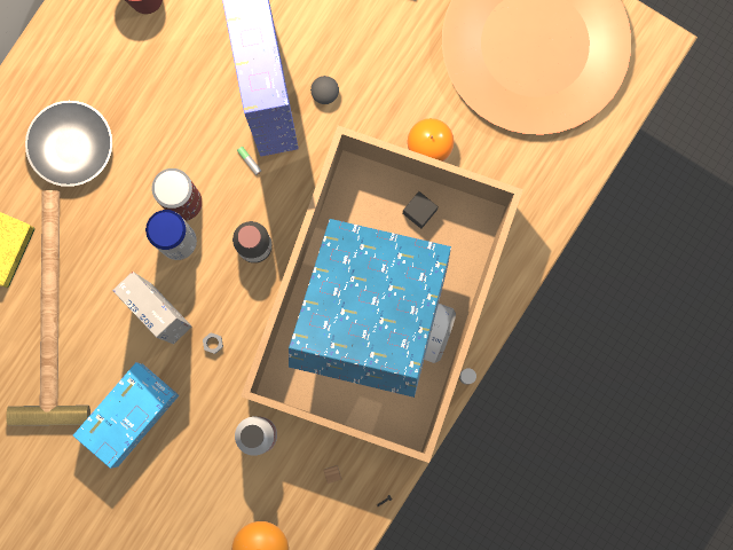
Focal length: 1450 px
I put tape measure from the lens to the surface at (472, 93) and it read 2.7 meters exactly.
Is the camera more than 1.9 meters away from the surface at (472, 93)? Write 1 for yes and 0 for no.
1
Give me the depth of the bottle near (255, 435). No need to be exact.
2.5 meters.
